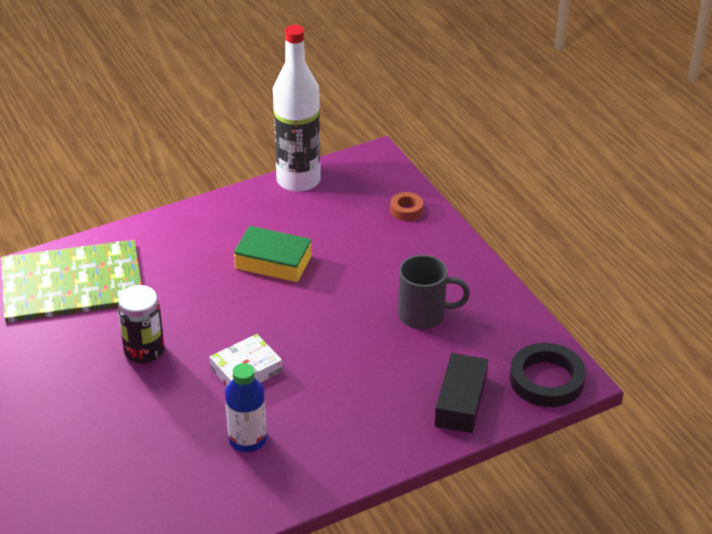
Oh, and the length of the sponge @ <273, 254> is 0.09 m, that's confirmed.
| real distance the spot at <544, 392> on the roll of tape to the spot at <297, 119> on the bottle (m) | 0.5 |
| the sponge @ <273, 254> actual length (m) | 0.09 |
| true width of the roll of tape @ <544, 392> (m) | 0.09 |
